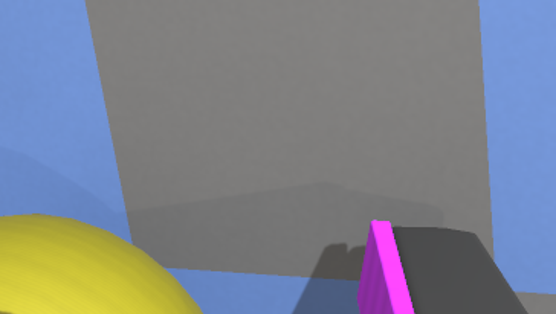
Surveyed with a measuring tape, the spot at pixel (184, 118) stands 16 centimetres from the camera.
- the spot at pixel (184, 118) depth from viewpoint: 16 centimetres
